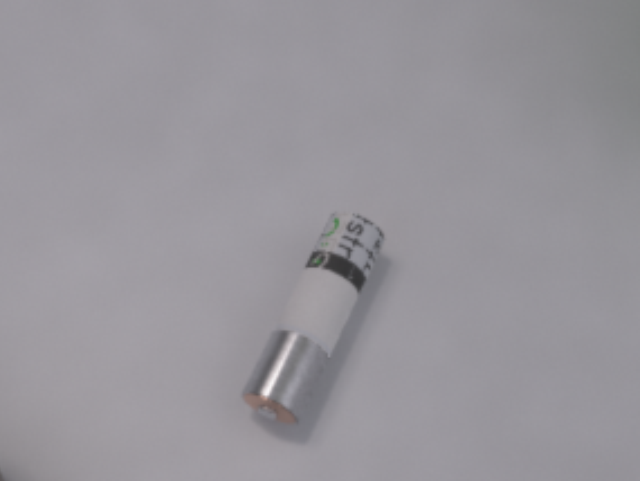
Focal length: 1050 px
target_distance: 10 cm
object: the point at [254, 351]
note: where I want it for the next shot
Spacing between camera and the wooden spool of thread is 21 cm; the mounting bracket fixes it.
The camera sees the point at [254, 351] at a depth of 25 cm.
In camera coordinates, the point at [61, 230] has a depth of 27 cm.
